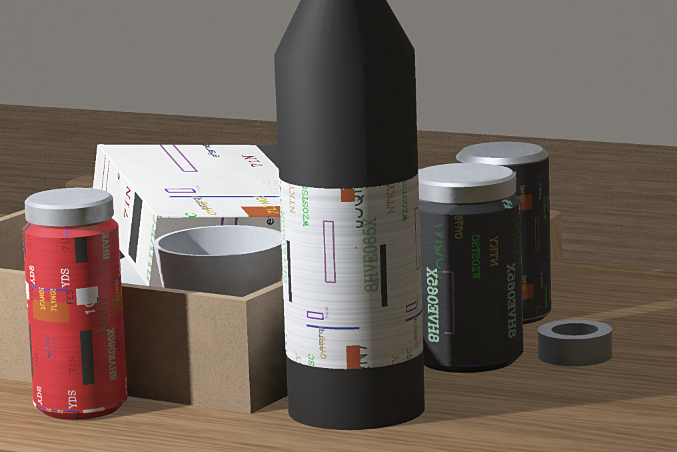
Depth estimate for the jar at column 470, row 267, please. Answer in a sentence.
The depth of the jar at column 470, row 267 is 182 centimetres.
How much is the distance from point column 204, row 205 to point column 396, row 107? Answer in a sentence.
The distance from point column 204, row 205 to point column 396, row 107 is 29 centimetres.
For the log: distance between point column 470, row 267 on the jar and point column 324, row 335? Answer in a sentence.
Measured in 3D, the distance from point column 470, row 267 on the jar to point column 324, row 335 is 15 centimetres.
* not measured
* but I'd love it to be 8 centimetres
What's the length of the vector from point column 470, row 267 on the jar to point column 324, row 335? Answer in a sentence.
Point column 470, row 267 on the jar and point column 324, row 335 are 15 centimetres apart.
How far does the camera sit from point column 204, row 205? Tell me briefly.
Point column 204, row 205 is at a depth of 194 centimetres.
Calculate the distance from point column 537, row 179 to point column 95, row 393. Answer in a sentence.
The segment joining point column 537, row 179 and point column 95, row 393 has a length of 37 centimetres.
